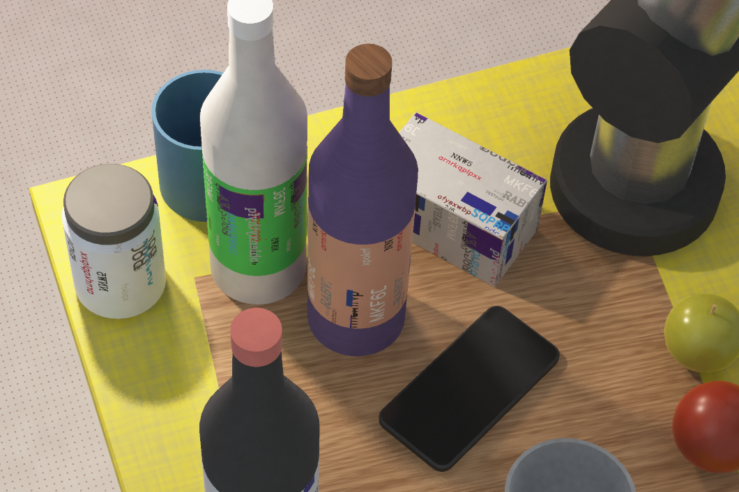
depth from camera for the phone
1371 mm
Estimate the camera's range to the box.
1396 mm
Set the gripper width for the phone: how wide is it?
69 mm
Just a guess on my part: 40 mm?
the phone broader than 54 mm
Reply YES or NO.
YES
